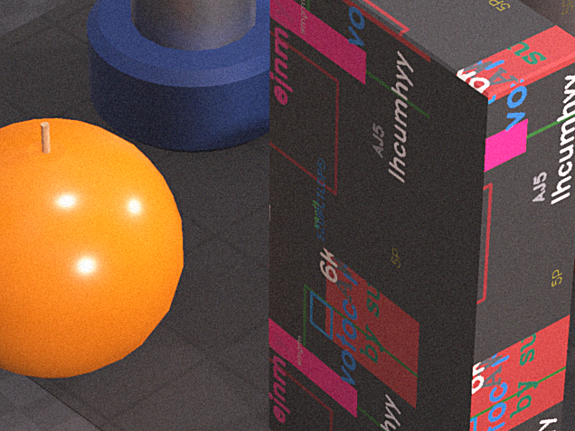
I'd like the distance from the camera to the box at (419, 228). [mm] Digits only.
845
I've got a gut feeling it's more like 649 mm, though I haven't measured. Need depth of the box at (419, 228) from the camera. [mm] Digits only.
845
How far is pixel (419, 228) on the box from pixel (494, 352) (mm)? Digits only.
41
